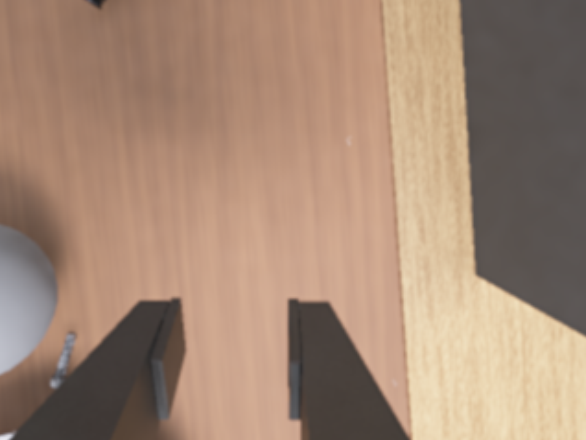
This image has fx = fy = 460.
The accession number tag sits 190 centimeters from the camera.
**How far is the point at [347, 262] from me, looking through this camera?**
Approximately 20.2 centimeters

